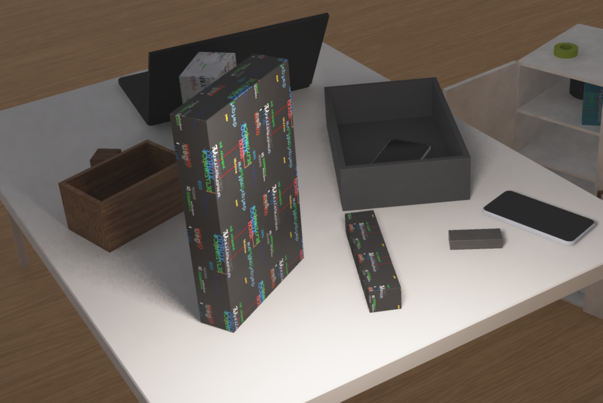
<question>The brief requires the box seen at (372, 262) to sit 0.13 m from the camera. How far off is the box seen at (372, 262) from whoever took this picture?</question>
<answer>Around 1.39 m</answer>
